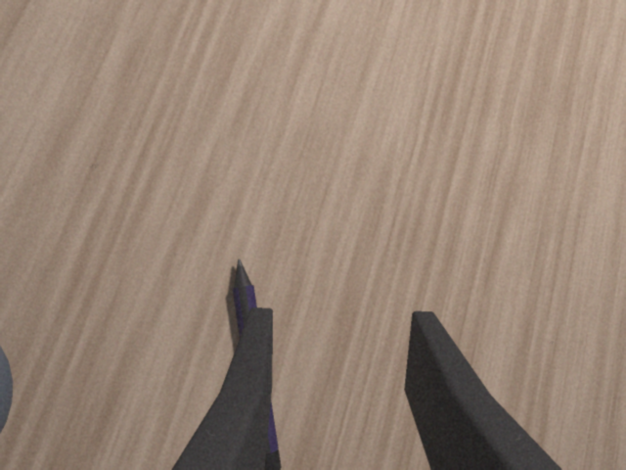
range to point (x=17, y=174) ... 19 cm
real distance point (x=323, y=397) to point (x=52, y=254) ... 12.4 cm
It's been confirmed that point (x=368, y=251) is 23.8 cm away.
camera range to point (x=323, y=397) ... 22.1 cm
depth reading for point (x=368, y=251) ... 23.8 cm
